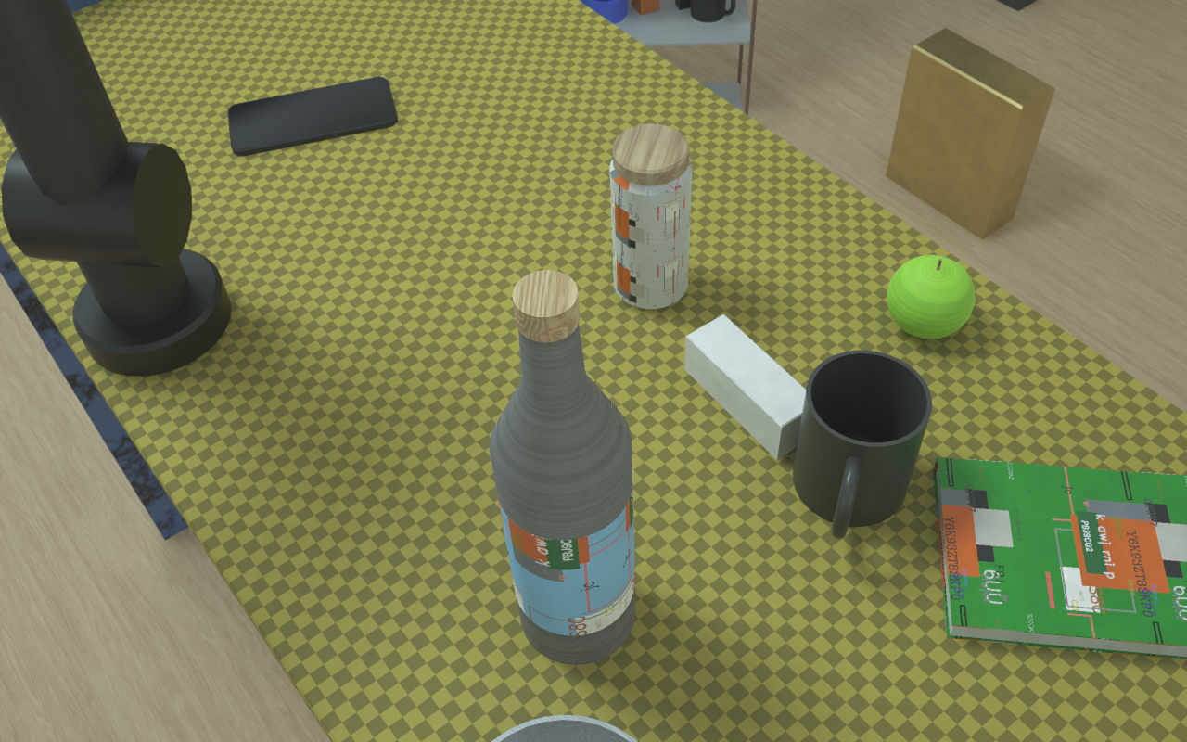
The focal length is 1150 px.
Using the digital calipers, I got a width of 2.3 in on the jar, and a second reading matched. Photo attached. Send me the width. 2.3 in
